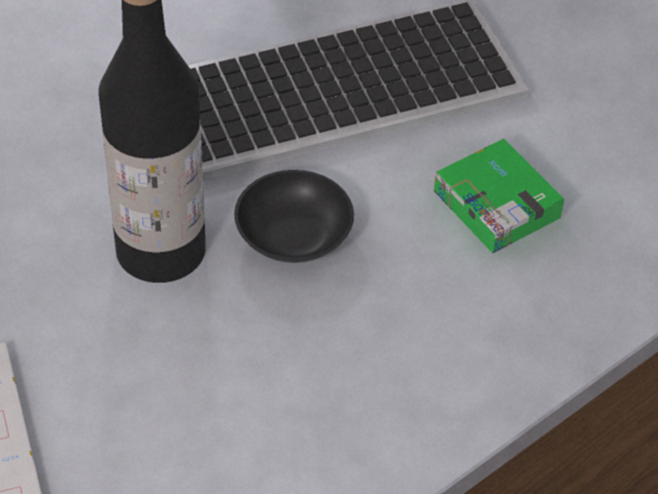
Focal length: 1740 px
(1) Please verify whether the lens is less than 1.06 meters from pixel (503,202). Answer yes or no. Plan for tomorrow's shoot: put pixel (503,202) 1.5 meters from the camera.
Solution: no
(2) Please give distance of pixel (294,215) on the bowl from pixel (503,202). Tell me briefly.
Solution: The direct distance between pixel (294,215) on the bowl and pixel (503,202) works out to 0.18 meters.
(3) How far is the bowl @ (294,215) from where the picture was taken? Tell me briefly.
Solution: Measured from the camera, the bowl @ (294,215) is 1.48 meters away.
